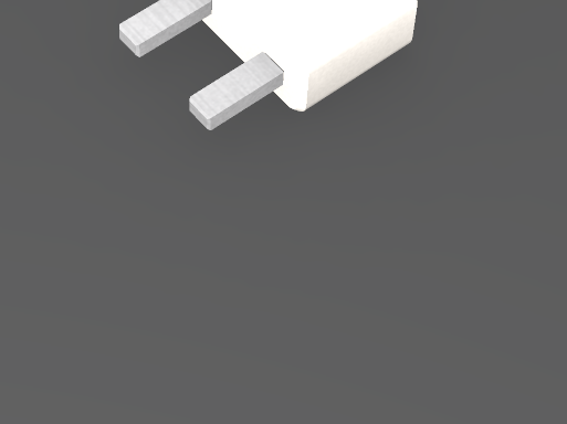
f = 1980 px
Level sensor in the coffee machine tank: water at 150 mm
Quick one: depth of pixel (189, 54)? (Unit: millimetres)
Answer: 390 mm
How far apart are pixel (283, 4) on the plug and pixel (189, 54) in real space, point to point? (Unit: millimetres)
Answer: 25 mm
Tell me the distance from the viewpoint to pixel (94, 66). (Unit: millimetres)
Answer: 388 mm
